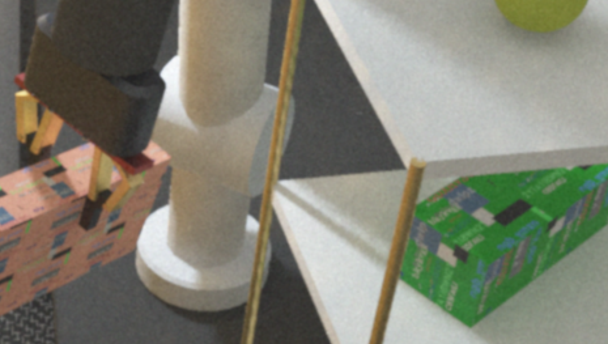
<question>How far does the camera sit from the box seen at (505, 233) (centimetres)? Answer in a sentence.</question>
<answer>The distance from the camera to the box seen at (505, 233) is 104cm.</answer>
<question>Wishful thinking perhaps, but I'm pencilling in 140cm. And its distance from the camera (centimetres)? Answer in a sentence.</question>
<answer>The distance from the camera to the box seen at (505, 233) is 104cm.</answer>
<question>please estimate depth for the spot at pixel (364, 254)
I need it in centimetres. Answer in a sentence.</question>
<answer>The depth of the spot at pixel (364, 254) is 110cm.</answer>
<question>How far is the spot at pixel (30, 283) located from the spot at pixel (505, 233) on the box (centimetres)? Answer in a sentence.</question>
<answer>As the crow flies, the spot at pixel (505, 233) on the box to the spot at pixel (30, 283) is 34cm.</answer>
